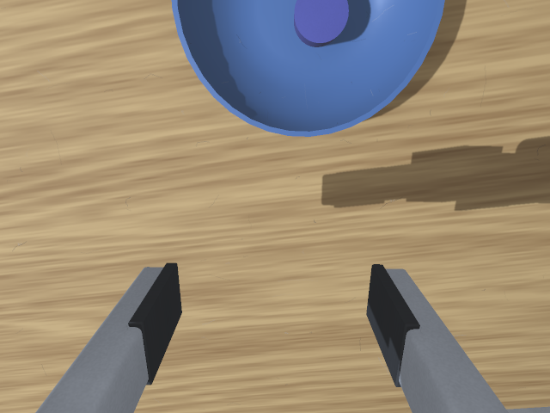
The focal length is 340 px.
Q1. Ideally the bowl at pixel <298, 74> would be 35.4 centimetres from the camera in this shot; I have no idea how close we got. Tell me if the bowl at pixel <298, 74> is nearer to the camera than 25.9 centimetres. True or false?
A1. true

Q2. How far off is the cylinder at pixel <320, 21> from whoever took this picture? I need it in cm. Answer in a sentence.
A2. Relative to the camera, the cylinder at pixel <320, 21> sits at a depth of 18 centimetres.

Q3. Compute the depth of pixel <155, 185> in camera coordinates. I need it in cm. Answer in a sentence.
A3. The distance from the camera to pixel <155, 185> is 24.3 centimetres.

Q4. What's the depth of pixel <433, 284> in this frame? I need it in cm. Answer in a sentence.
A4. Pixel <433, 284> has a depth from the camera of 26.1 centimetres.

